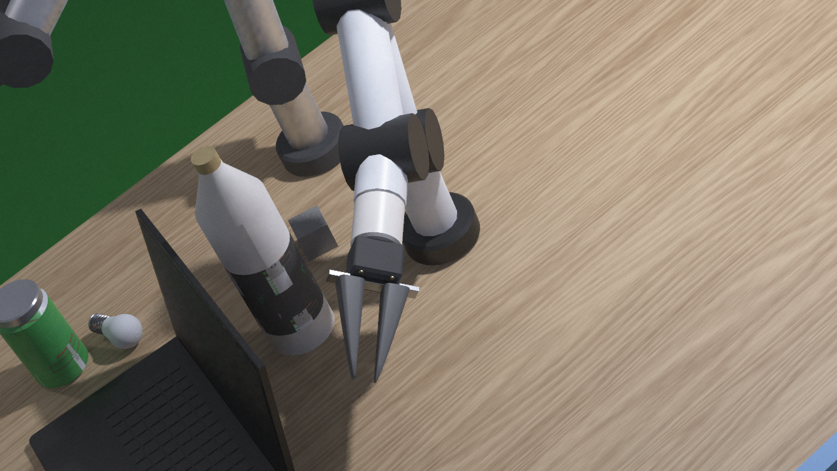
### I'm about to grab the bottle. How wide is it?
Roughly 0.09 m

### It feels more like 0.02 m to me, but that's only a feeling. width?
Roughly 0.09 m

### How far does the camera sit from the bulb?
Roughly 2.08 m

